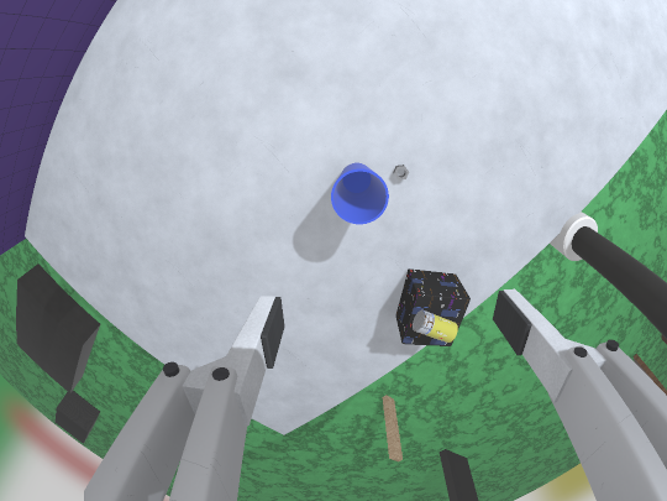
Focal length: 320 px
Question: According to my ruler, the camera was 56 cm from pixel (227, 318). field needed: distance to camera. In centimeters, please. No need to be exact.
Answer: 56 cm

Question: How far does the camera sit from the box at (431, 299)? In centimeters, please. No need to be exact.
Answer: ~44 cm

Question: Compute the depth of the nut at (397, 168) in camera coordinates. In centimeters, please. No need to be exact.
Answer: ~42 cm

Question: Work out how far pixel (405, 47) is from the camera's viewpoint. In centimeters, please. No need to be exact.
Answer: ~36 cm

